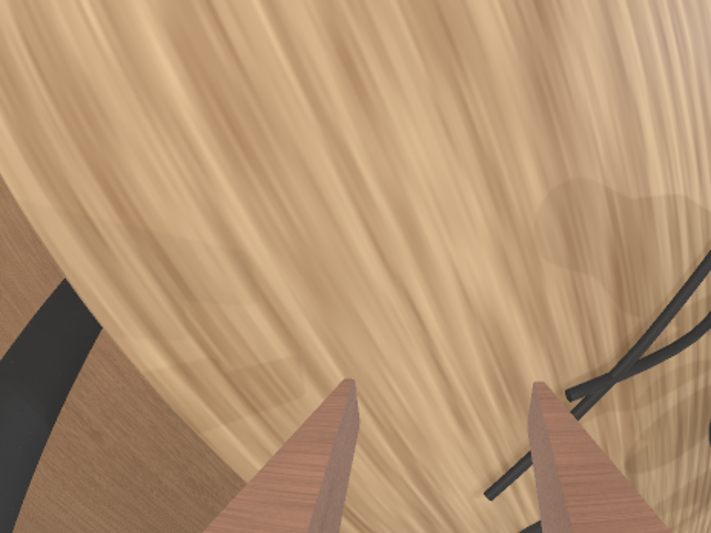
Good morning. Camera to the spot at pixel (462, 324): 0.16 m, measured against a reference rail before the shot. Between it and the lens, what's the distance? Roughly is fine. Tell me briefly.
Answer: From what you told me, 0.16 m.
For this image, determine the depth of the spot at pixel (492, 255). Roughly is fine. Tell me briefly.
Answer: That's 0.15 m.
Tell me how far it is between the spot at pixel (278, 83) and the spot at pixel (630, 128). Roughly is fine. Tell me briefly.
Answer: Straight line: 0.11 m.
